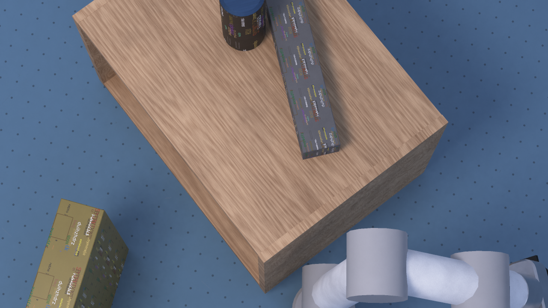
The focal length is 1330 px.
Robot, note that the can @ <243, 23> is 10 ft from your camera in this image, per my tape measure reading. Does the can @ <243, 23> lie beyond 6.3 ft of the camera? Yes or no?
Yes.
